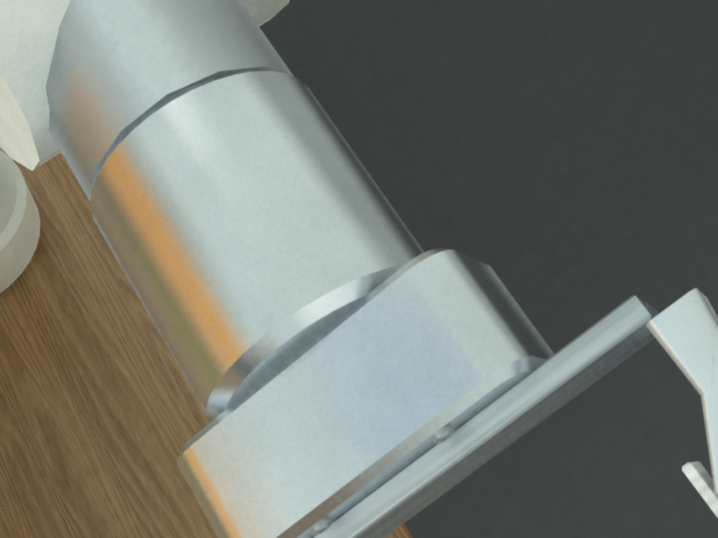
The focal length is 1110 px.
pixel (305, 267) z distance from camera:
23.6 centimeters.
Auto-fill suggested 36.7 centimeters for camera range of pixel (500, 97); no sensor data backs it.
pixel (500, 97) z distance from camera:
156 centimeters.
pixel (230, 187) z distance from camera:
24.5 centimeters.
